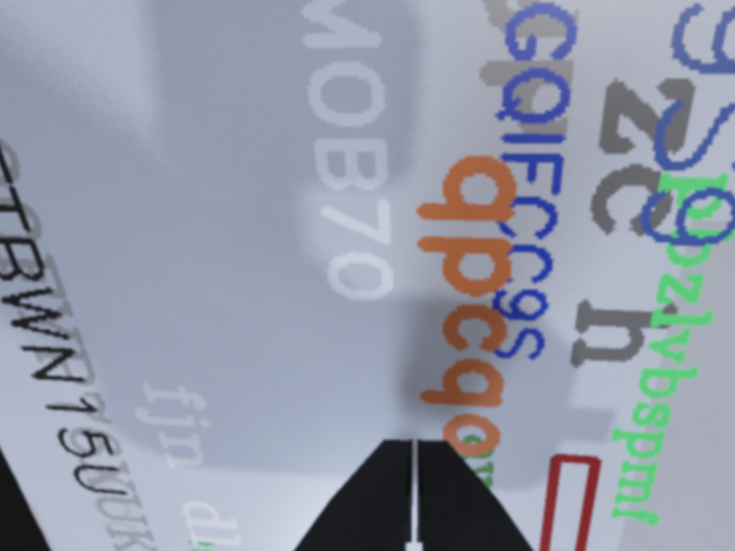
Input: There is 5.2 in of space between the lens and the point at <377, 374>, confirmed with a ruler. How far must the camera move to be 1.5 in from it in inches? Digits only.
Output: 3.7
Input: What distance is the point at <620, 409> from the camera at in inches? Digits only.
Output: 4.9
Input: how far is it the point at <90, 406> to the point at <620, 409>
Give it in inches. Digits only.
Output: 5.2
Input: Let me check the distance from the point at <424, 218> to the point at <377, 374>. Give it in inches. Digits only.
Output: 1.6
